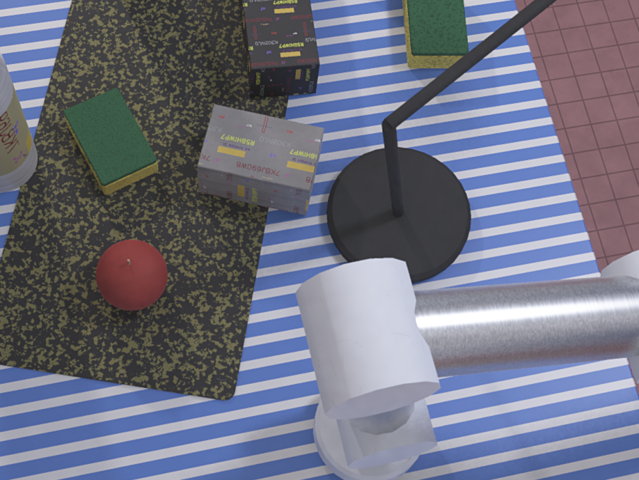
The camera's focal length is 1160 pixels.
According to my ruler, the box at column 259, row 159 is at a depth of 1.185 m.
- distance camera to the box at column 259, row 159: 1.185 m
